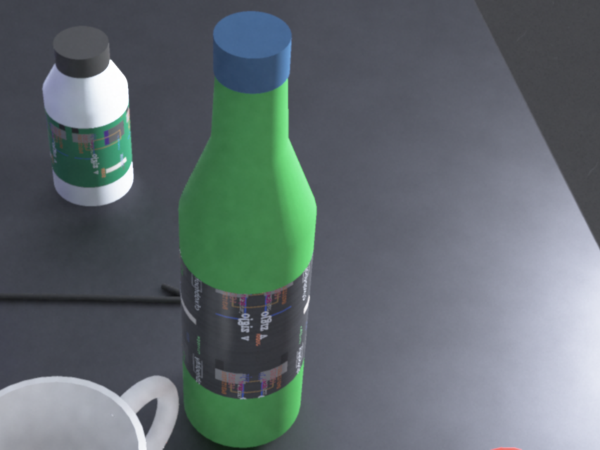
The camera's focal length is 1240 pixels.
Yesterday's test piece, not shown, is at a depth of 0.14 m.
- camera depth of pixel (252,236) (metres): 0.52
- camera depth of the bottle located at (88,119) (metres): 0.69
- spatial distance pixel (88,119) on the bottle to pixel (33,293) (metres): 0.1
